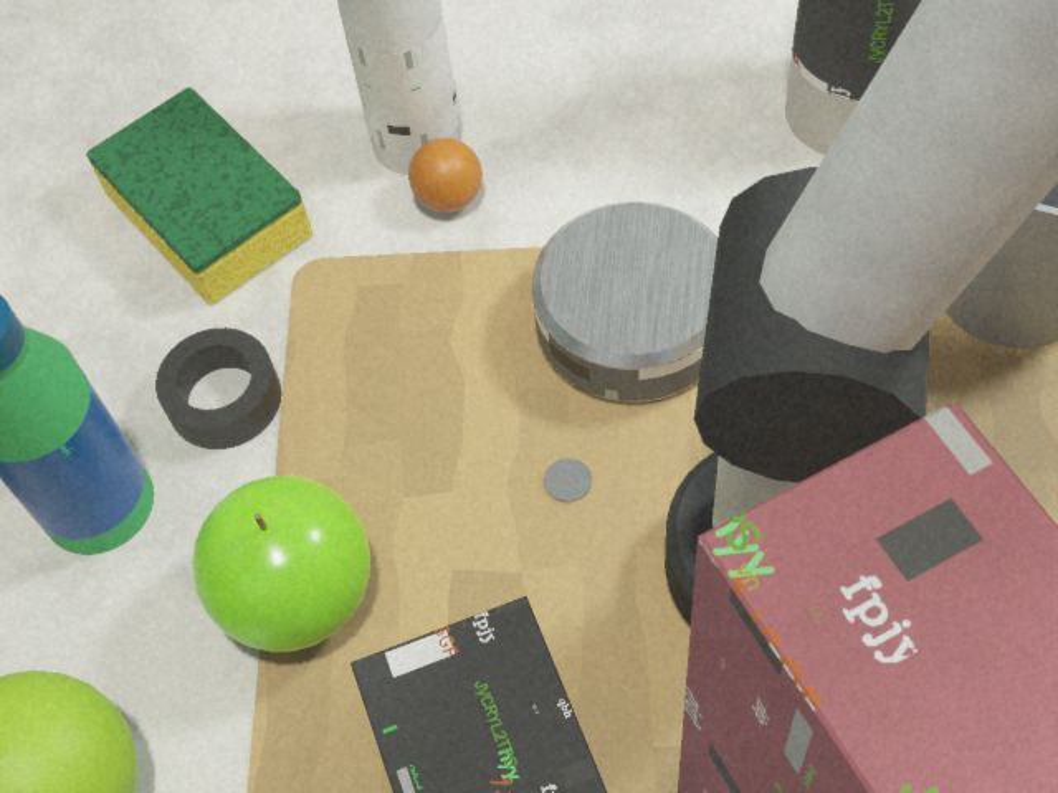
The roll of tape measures 5 cm across.
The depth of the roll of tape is 62 cm.
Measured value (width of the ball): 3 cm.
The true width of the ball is 3 cm.
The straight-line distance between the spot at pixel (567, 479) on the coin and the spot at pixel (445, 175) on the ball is 14 cm.
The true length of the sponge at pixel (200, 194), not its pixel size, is 9 cm.
